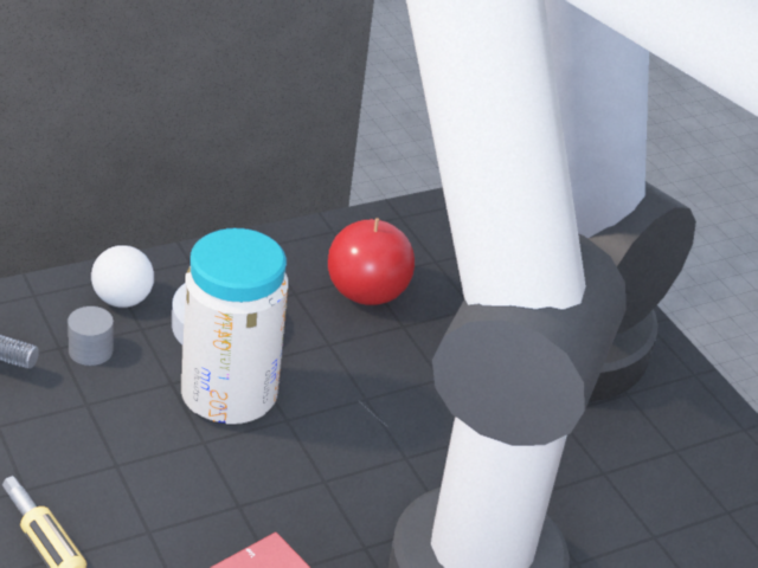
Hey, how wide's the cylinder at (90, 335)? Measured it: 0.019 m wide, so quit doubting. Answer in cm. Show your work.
Real span = 1.9 cm (as stated)
Answer: 1.9 cm
